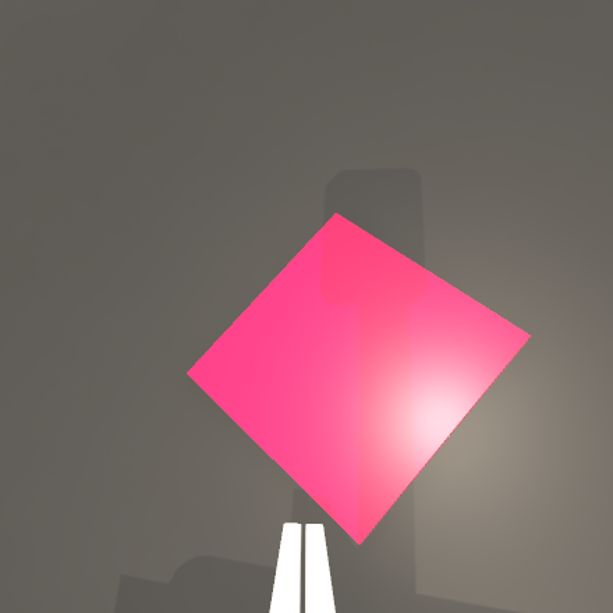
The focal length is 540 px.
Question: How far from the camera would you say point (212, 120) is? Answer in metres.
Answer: 0.236 metres

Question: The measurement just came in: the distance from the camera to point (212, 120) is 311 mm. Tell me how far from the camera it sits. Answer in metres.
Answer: 0.311 metres

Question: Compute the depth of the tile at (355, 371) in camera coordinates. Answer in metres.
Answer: 0.224 metres

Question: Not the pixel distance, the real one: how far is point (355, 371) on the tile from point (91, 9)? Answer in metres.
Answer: 0.345 metres

